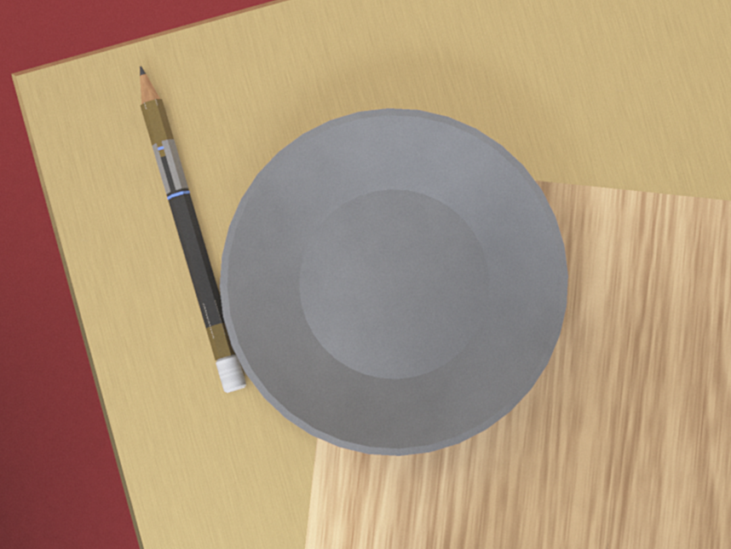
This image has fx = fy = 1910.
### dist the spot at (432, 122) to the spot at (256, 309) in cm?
10.7 centimeters

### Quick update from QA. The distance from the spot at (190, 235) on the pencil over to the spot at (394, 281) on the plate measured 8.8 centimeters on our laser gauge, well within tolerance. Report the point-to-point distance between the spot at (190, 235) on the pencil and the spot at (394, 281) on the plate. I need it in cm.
8.8 centimeters

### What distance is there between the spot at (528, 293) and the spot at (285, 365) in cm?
10.6 centimeters

